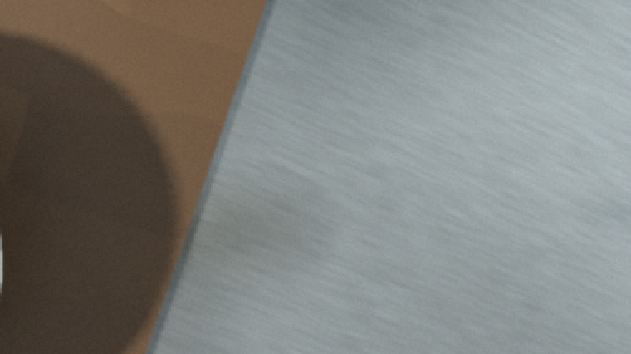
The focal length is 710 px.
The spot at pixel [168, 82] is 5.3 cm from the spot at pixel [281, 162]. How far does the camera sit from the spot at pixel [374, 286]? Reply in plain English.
That's 29 cm.

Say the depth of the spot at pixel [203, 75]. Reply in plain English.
The depth is 26.8 cm.

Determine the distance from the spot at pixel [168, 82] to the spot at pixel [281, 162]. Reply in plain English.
It's 5.3 cm, as stated.

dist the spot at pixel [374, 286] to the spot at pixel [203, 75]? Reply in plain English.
10.8 cm

